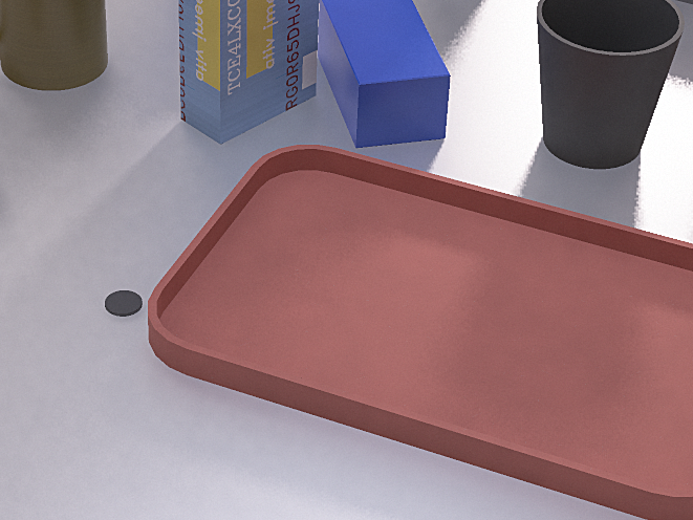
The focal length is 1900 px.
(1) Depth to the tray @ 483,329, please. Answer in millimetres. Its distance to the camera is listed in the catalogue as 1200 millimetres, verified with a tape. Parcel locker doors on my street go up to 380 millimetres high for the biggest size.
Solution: 1200 millimetres
